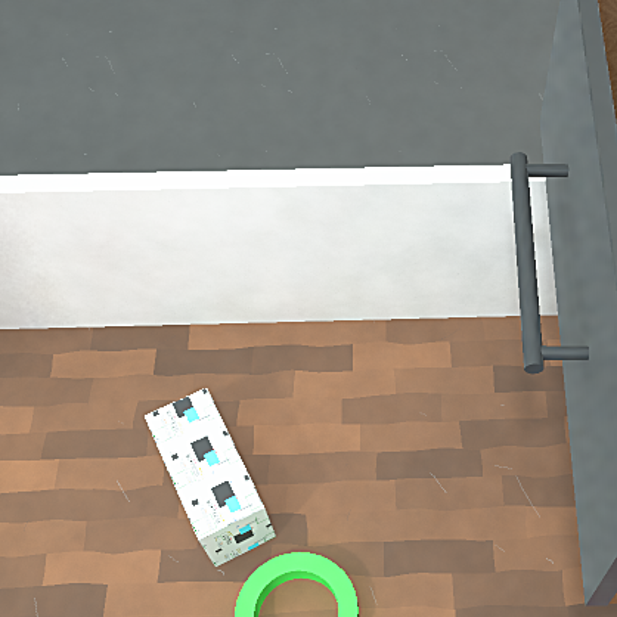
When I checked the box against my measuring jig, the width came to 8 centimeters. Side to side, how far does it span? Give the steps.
Real size: about 8.0 cm (as stated)
No estimate is needed, so the answer is 8.0 cm.
